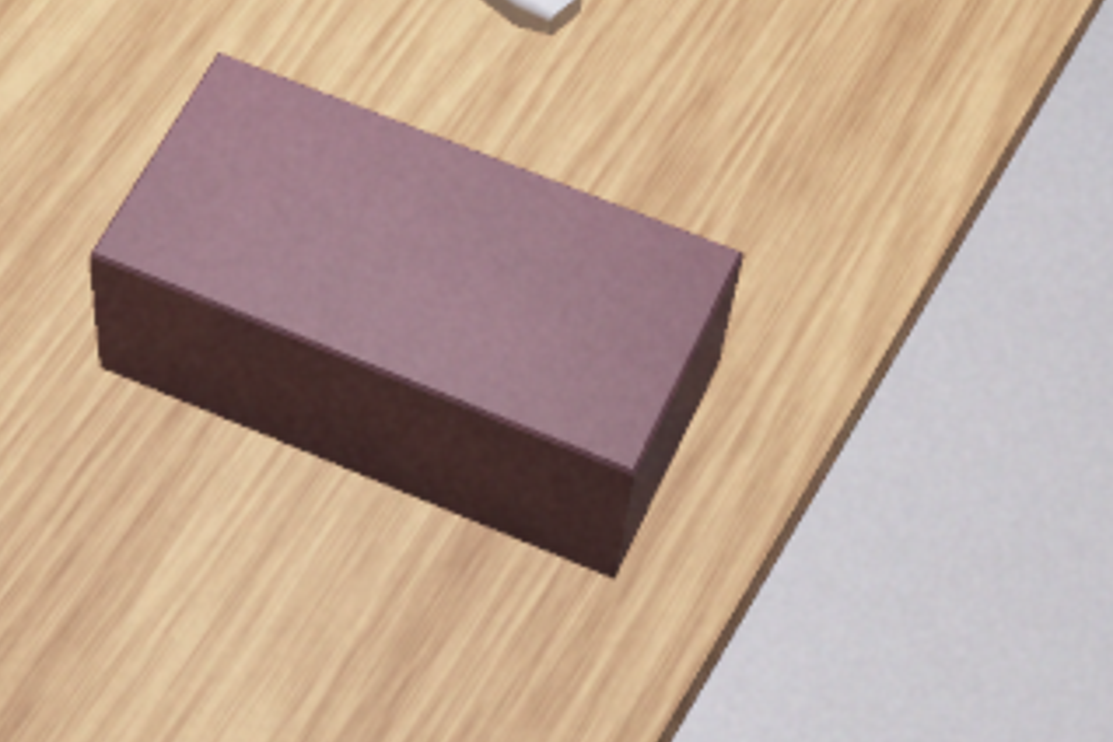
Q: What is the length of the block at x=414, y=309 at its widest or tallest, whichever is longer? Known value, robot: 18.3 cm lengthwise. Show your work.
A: True size ≈ 18.3 cm (as stated)
No estimate is needed, so the answer is 18.3 cm.
